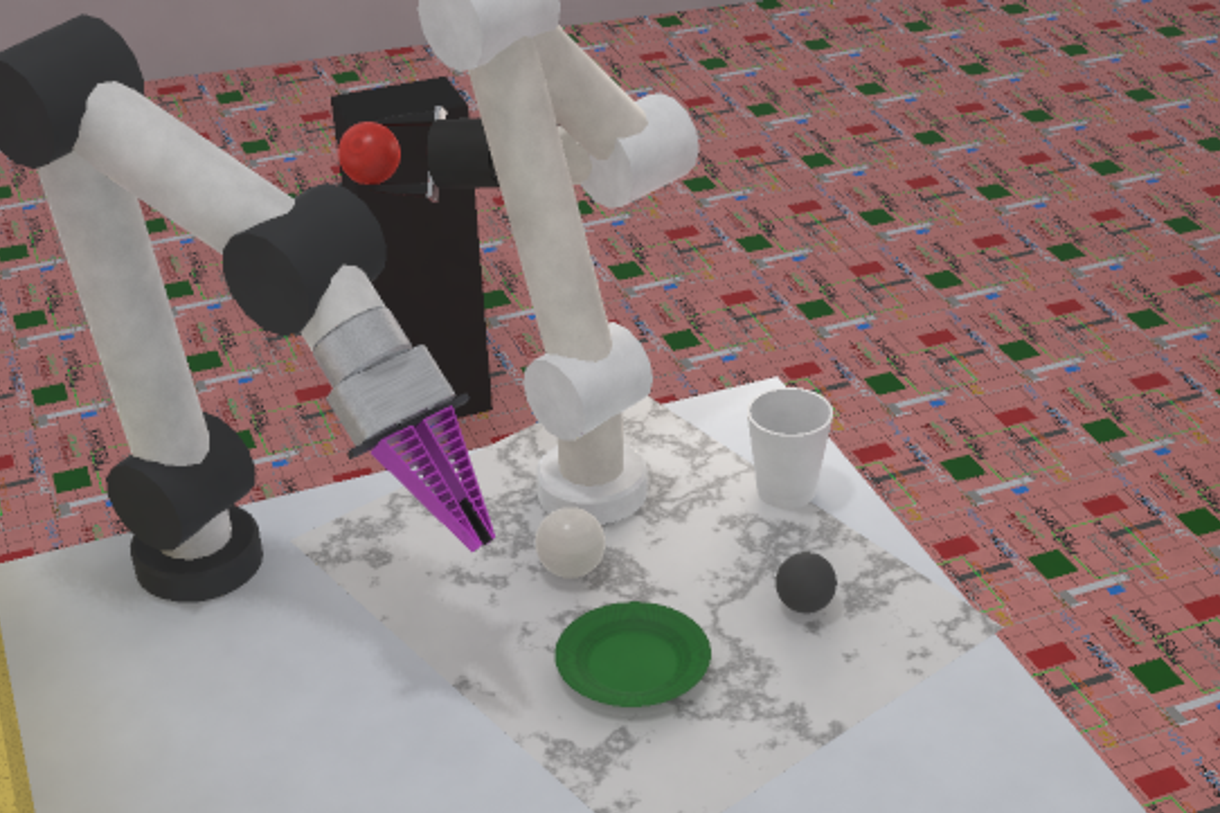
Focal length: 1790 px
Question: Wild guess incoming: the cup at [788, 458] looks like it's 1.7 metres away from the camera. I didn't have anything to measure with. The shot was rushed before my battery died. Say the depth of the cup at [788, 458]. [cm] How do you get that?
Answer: Actual size ~ 7.0 cm
Endpoints: (752, 448), (824, 448)
Size in pixels = 824 - 752 = 72 px
Distance from the camera = focal length * actual size / size in pixels = 1790 * 7.0 / 72 = 174.0 cm
